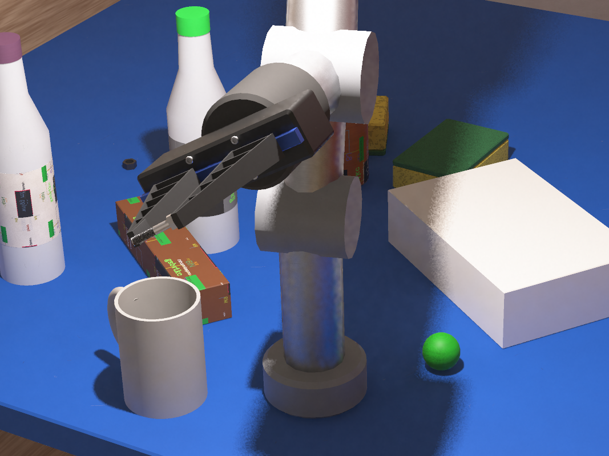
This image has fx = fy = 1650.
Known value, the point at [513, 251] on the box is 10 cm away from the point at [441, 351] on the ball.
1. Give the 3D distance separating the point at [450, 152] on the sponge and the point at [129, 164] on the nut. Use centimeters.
25 cm
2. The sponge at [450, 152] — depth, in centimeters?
127 cm
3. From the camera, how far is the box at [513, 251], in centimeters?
109 cm
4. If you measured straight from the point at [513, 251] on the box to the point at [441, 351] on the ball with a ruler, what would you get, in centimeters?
10 cm
